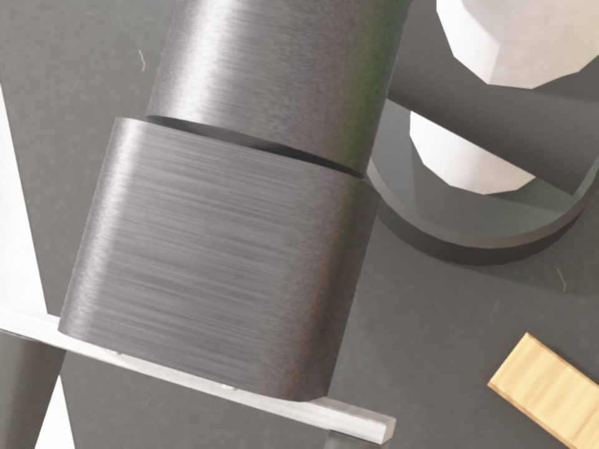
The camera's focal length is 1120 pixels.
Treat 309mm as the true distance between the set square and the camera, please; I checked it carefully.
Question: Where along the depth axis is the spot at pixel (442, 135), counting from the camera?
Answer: approximately 491mm

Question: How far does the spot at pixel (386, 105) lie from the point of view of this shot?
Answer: approximately 541mm

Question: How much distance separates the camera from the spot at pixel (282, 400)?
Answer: approximately 306mm

